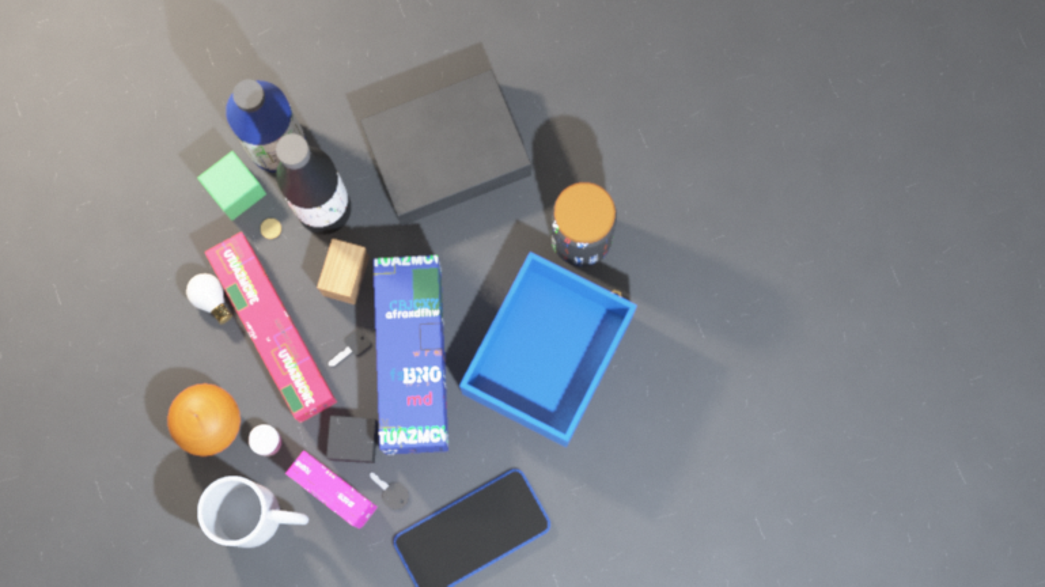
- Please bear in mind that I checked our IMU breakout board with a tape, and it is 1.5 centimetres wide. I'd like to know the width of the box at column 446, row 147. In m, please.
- 0.15 m.
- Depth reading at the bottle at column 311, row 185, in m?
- 1.54 m.
